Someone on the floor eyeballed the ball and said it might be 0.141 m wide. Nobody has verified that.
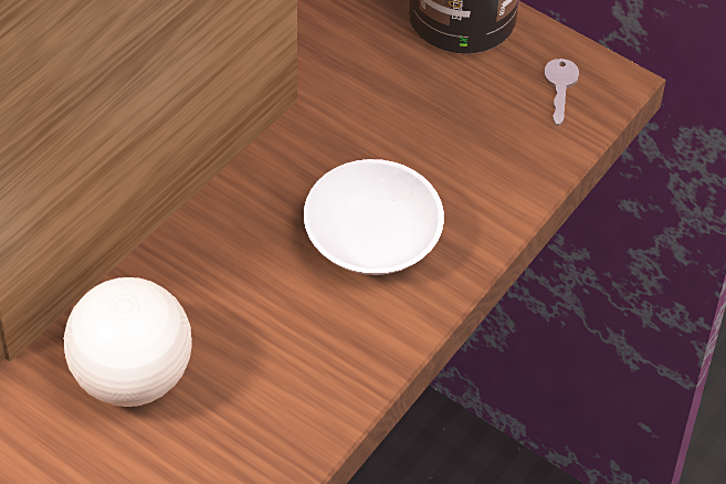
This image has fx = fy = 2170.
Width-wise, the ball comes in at 0.065 m.
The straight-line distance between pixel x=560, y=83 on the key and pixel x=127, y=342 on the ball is 0.331 m.
